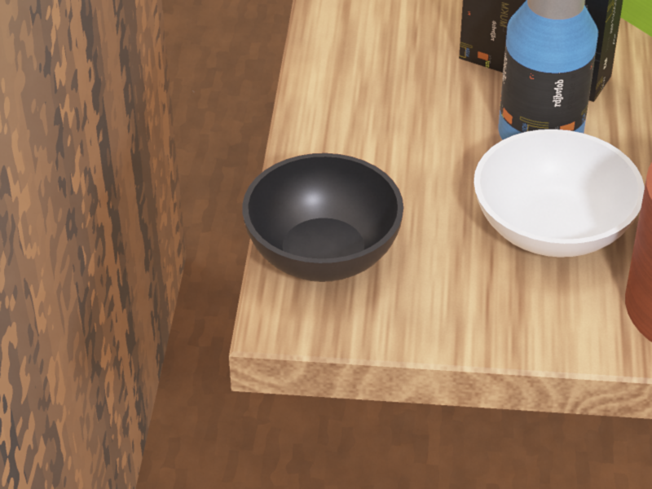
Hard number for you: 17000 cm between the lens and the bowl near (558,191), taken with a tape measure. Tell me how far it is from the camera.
I think there's been a mix-up: it looks like 85.4 cm, not 17000 cm.

